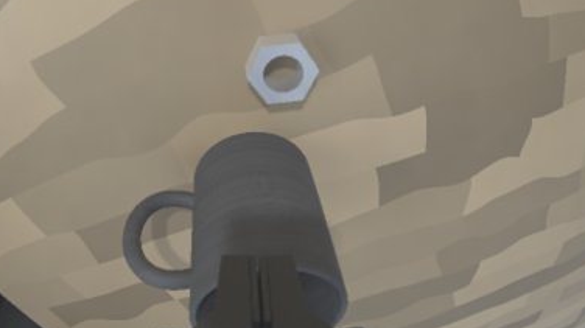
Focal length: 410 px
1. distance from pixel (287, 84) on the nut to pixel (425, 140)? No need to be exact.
Measured point to point, pixel (287, 84) on the nut and pixel (425, 140) are 0.11m apart.
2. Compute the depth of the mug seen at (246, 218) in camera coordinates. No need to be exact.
In camera coordinates, the mug seen at (246, 218) has a depth of 0.18m.
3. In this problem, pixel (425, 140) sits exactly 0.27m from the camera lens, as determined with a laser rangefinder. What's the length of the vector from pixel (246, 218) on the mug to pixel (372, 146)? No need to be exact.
The straight-line distance between pixel (246, 218) on the mug and pixel (372, 146) is 0.11m.
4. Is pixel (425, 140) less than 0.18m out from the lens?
no
